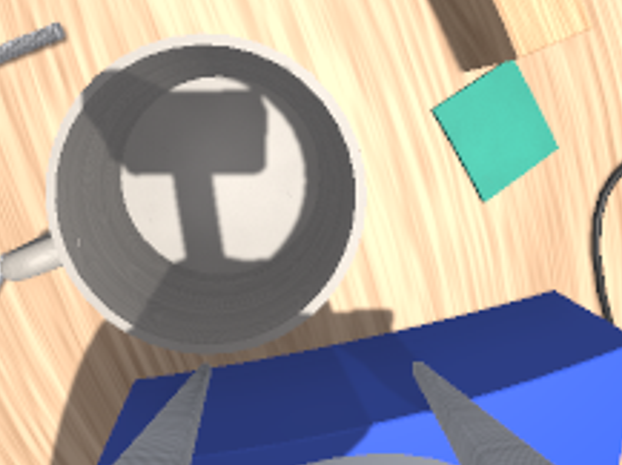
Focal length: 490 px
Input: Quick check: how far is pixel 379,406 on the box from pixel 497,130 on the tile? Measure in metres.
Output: 0.127m
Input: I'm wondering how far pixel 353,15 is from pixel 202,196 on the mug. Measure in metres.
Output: 0.099m
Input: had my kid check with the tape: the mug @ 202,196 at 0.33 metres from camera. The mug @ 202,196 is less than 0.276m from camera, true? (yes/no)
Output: no
